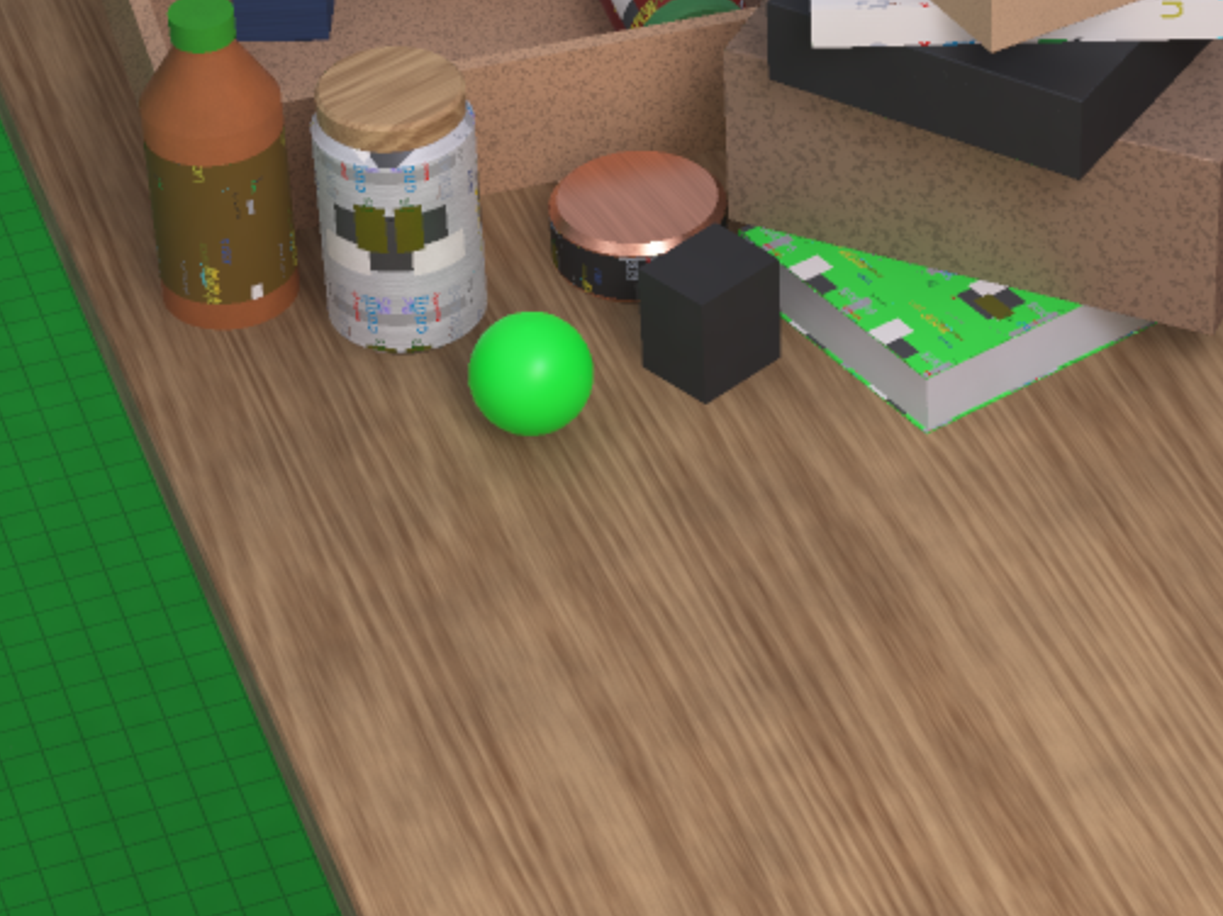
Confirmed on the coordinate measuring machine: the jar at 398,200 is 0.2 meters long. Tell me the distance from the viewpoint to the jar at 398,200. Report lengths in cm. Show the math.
Actual size = 20.0 cm (your figure)
Endpoints: (386, 46), (410, 352)
Size in the image = √((410 − 386)² + (352 − 46)²) = 307 px
Focal length ≈ 4650 px
Distance from the camera = focal length × actual size ÷ size in the image = 4650 × 20.0 ÷ 307 = 302.9 cm
